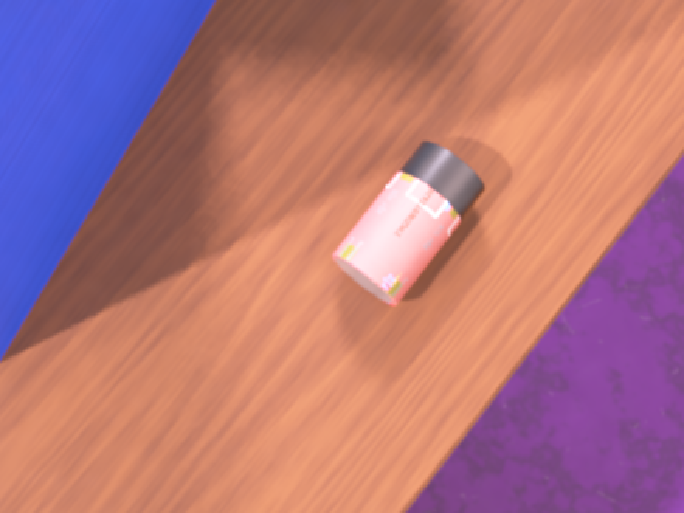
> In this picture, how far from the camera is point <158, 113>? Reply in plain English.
Depth: 0.562 m.
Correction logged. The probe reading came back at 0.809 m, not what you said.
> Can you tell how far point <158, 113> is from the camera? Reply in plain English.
The camera is 0.809 m from point <158, 113>.
